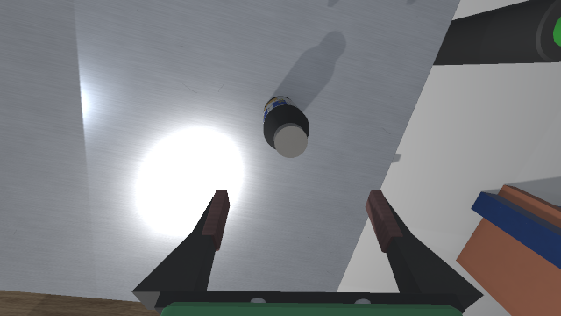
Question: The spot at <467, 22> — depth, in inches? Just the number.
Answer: 16.5

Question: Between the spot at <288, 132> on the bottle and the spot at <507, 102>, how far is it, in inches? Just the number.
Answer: 58

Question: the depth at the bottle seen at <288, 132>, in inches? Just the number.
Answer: 7.9

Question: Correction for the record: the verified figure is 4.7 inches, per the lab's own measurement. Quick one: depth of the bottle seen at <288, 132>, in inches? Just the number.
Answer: 4.7

